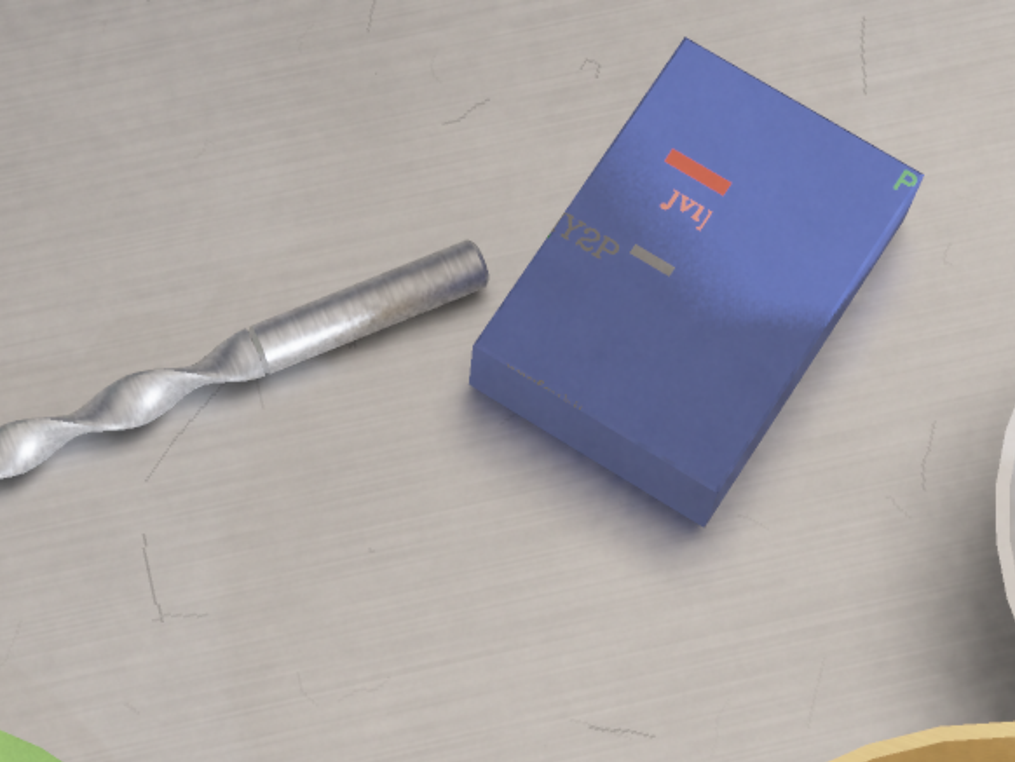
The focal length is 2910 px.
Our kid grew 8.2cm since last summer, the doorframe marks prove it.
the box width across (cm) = 6.7
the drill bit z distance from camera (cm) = 68.4
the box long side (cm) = 9.7
